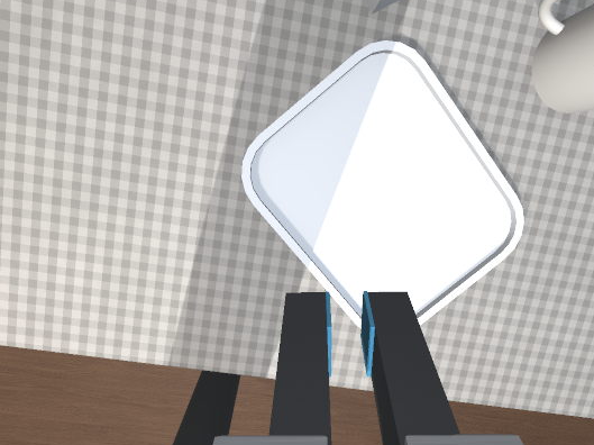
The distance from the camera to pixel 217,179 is 379 mm.
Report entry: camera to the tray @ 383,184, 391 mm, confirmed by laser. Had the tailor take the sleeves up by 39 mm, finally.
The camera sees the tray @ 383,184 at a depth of 391 mm.
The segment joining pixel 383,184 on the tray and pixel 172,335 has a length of 271 mm.
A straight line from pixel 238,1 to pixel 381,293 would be 336 mm long.
